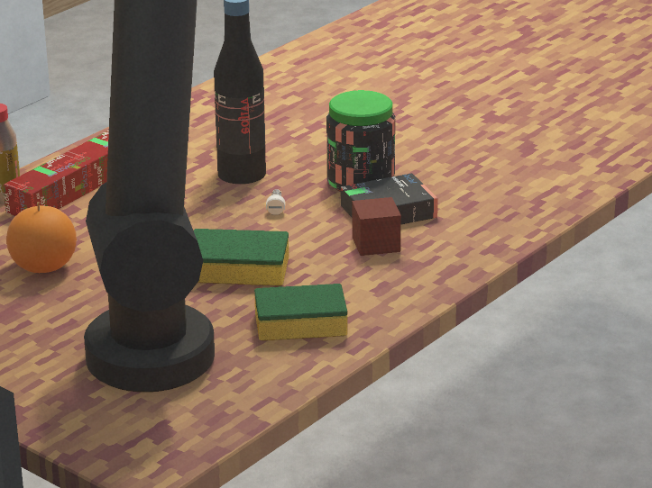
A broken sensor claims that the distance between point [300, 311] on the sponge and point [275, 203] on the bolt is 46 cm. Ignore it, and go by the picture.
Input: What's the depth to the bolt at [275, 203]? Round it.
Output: ~222 cm
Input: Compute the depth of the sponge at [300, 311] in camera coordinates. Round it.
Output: ~197 cm
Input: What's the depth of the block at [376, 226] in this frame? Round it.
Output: ~212 cm
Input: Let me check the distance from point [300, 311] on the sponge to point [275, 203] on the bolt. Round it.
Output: ~28 cm
